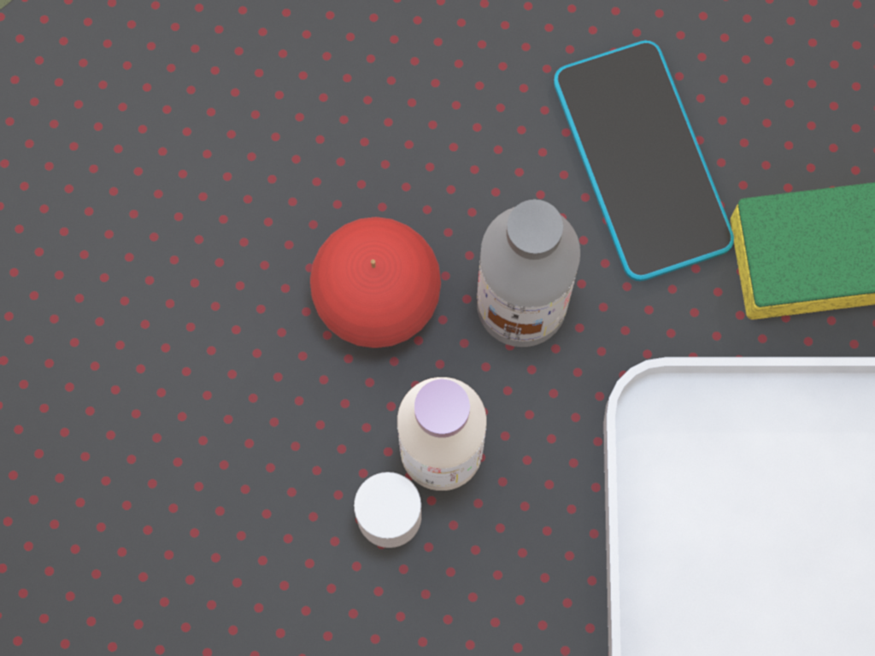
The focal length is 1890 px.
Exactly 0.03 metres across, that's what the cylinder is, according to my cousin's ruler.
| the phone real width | 0.06 metres. |
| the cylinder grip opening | 0.03 metres. |
